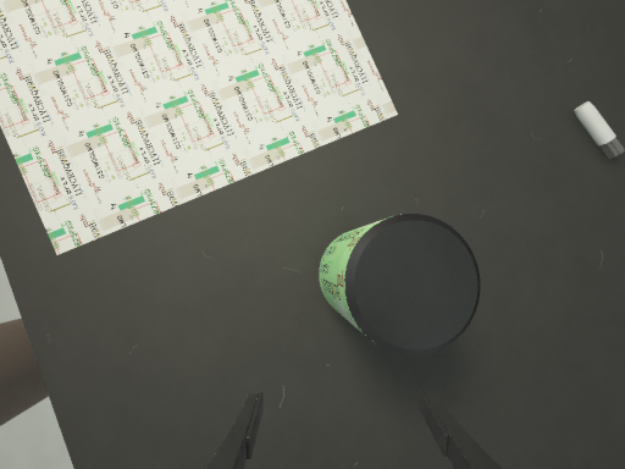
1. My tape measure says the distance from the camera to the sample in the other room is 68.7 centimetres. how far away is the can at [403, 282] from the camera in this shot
17.2 centimetres.
